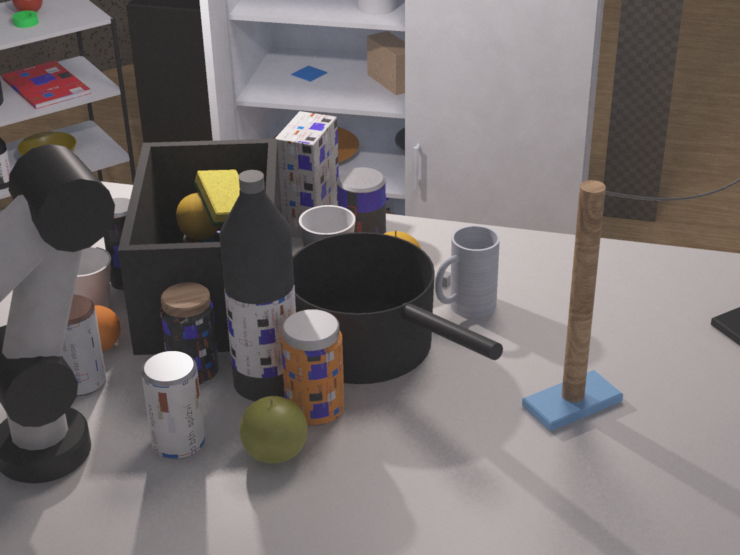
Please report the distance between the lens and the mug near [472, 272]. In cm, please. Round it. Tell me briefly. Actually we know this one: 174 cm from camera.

In camera coordinates, the mug near [472, 272] has a depth of 174 cm.

